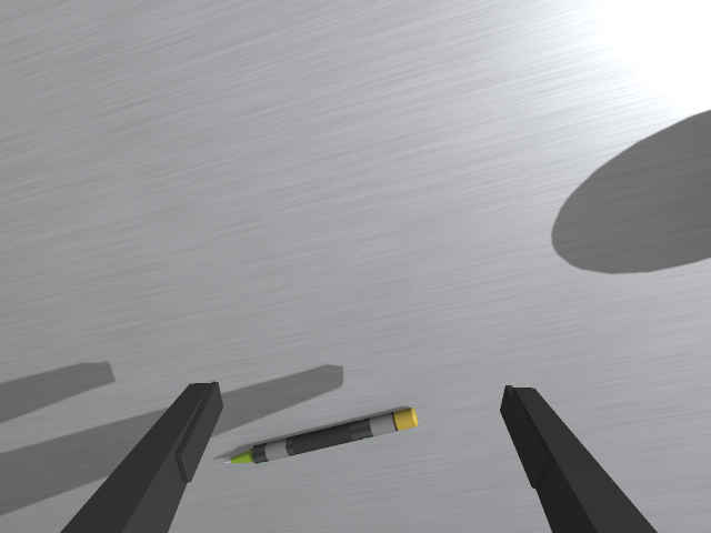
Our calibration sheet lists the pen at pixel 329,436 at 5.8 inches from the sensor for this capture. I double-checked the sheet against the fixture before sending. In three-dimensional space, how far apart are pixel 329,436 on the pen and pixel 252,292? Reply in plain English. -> Straight line: 2.6 inches.
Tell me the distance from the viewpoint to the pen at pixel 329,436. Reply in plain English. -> It's 5.8 inches away.
